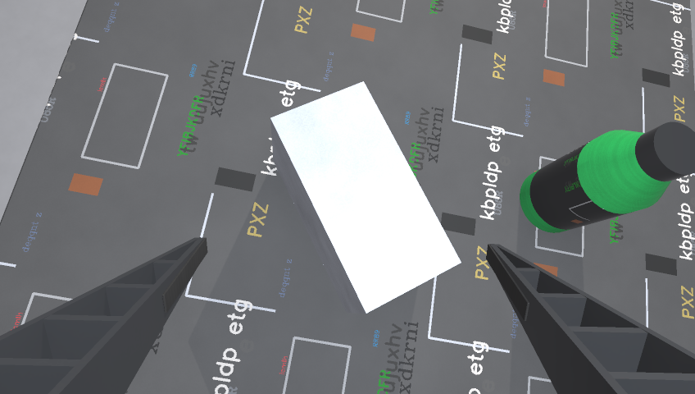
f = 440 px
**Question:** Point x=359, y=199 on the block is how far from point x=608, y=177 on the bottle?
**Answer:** 5.8 inches

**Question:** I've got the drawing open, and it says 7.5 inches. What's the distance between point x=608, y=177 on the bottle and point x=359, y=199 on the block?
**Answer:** 7.5 inches

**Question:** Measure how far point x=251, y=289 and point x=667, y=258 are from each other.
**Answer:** 16.5 inches

